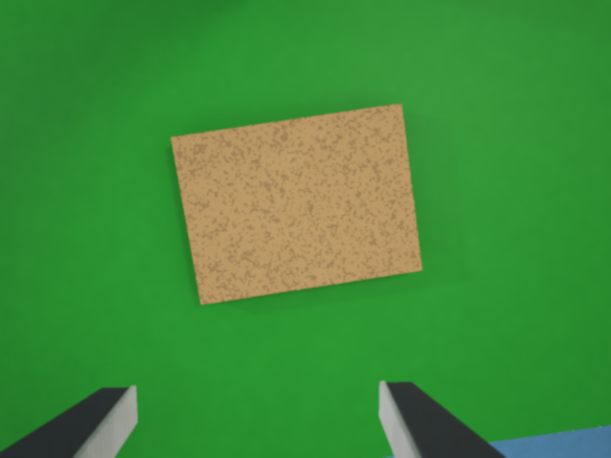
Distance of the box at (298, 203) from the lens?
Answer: It's roughly 40.3 cm from the lens.
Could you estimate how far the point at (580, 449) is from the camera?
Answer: It's about 141.4 cm away.
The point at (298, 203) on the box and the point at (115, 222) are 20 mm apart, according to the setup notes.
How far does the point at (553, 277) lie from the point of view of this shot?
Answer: Looks like 44.8 cm.
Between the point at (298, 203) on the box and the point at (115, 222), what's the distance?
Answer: Roughly 20 cm. The 20 mm figure must have the wrong number or unit.
